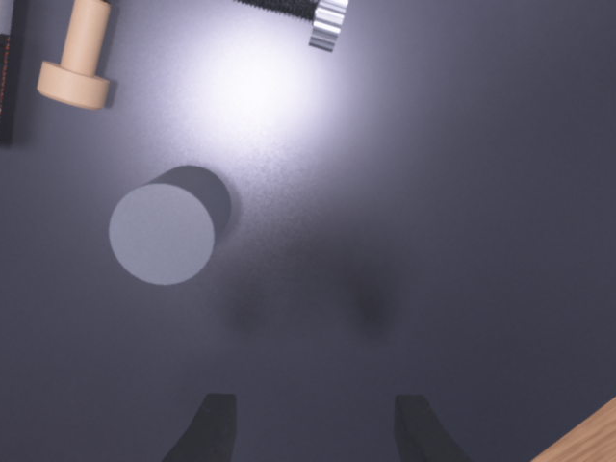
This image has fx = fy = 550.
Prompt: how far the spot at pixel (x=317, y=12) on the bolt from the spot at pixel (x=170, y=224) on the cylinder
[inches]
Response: roughly 2.8 inches

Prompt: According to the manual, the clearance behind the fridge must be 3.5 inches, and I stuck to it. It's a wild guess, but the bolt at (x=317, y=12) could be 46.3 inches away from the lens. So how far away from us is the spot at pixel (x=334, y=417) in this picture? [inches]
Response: roughly 8.1 inches

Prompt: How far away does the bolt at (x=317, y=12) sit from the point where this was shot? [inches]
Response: roughly 6.1 inches

